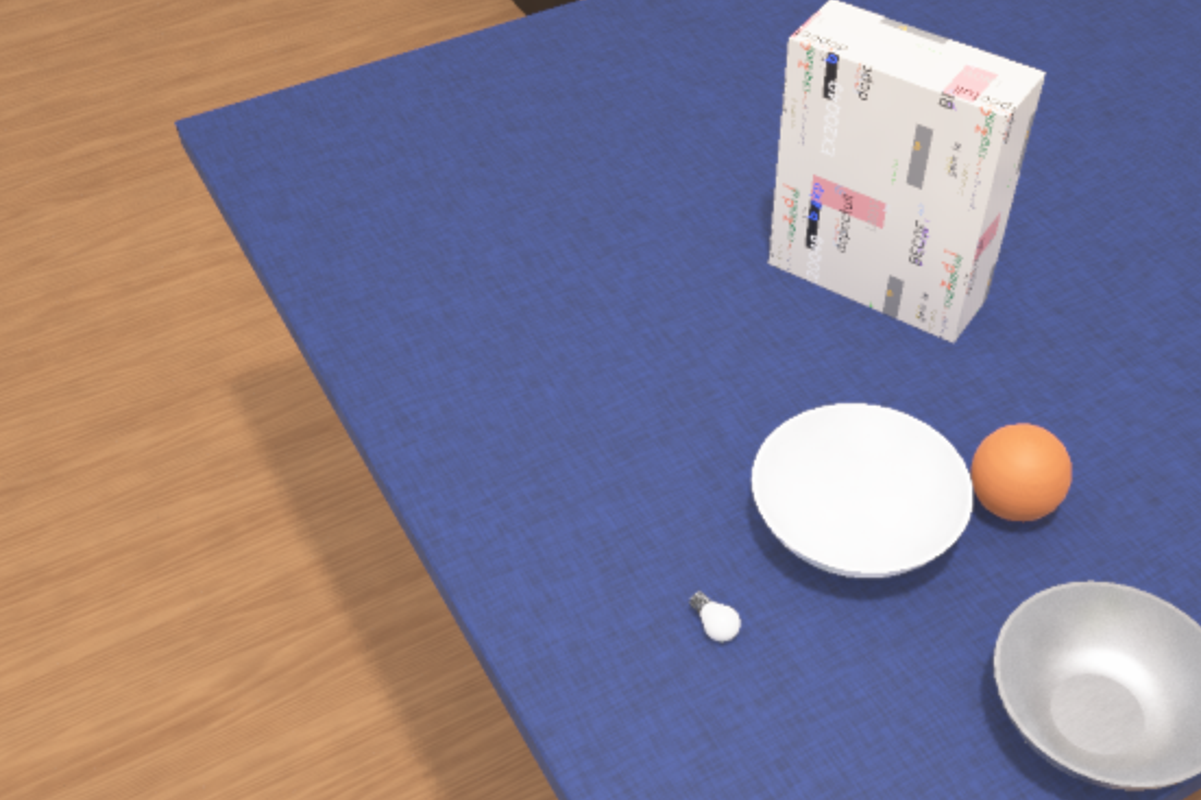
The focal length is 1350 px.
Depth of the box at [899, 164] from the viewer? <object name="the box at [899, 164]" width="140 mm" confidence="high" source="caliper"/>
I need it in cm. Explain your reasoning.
Real size ~ 14.0 cm (given)
Opposite edges: (781, 133), (1008, 209)
Size in pixels = sqrt((1008 - 781)**2 + (209 - 133)**2) = 239 px
Distance = focal length * real size / size in pixels = 1350 * 14.0 / 239 = 79.1 cm
